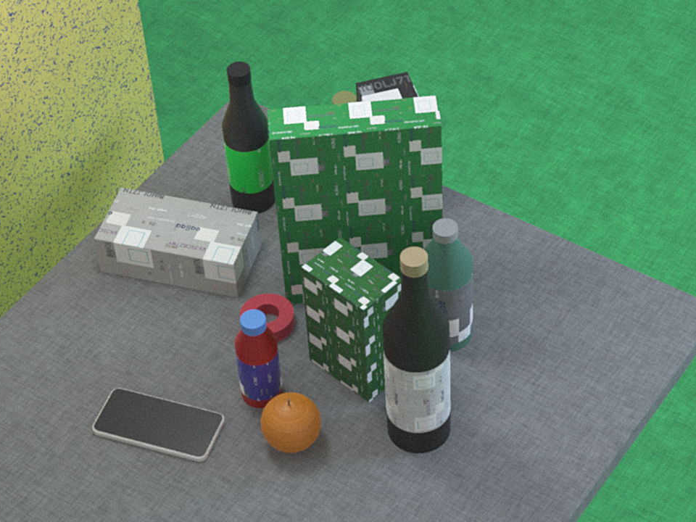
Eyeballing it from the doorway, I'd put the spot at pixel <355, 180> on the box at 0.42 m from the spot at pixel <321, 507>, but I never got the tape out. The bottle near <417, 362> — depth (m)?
2.09
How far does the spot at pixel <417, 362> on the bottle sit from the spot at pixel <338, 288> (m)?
0.14
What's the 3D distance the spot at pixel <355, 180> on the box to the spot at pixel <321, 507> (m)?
0.39
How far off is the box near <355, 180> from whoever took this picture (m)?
2.23
